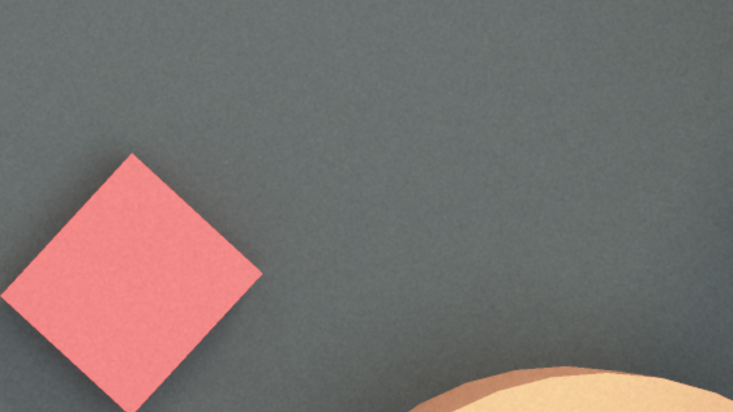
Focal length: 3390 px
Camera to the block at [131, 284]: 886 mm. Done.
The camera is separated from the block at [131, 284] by 886 mm.
